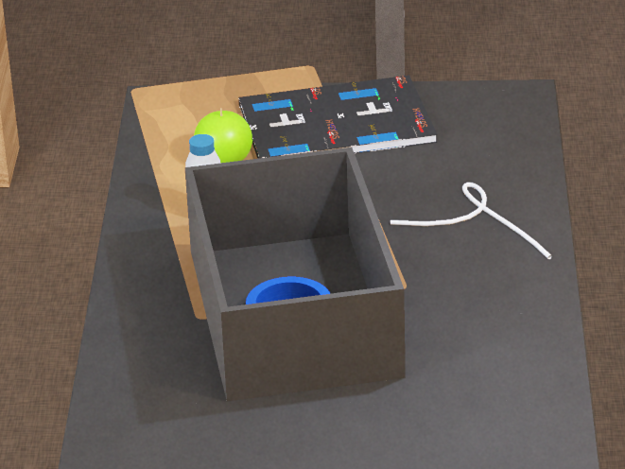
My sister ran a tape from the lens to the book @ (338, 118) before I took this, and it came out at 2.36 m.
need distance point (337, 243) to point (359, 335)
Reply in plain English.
As the crow flies, point (337, 243) to point (359, 335) is 0.22 m.

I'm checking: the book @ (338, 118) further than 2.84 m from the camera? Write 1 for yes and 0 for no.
0

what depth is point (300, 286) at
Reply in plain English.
Measured from the camera, point (300, 286) is 2.11 m away.

